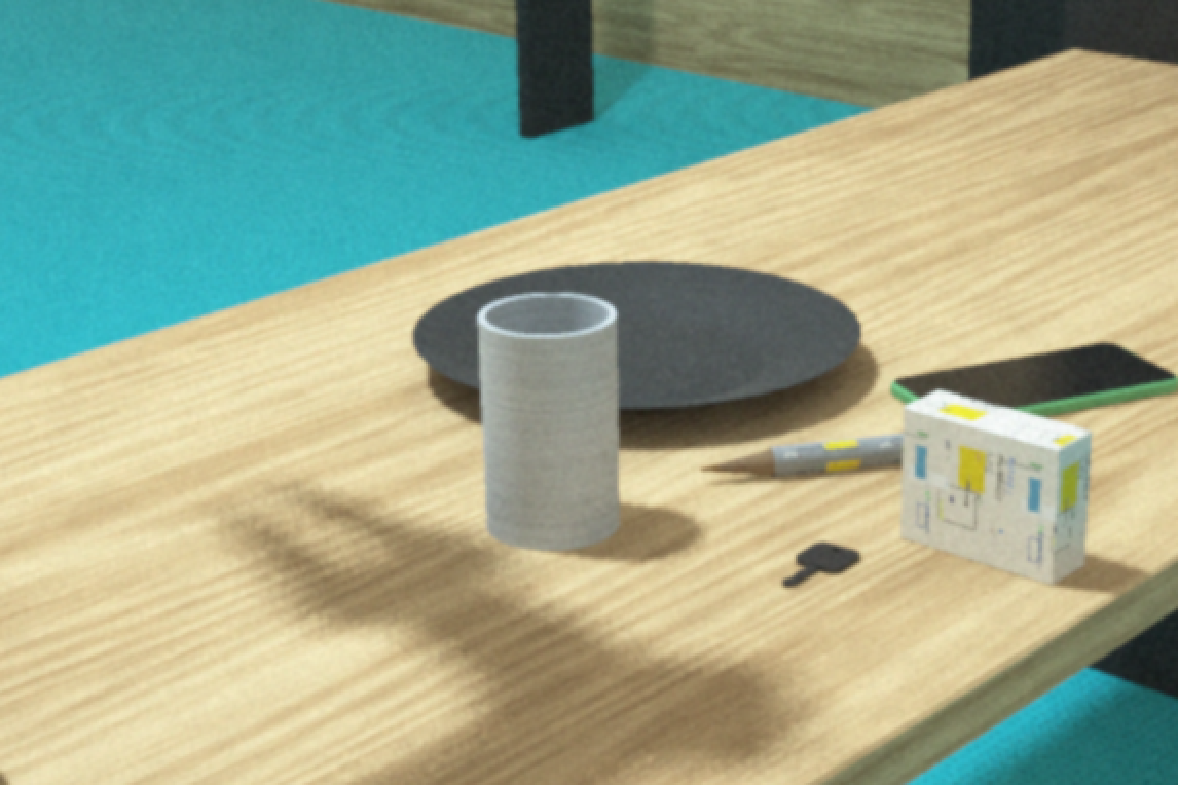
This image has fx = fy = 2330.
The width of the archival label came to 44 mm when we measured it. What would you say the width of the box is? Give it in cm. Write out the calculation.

Distance from the camera ≈ 109.1 cm
Endpoints: (903, 463), (1086, 512)
Size in the image = √((1086 − 903)² + (512 − 463)²) = 189 px
True size = distance from the camera × size in the image ÷ focal length = 109.1 × 189 ÷ 2330 = 8.8 cm
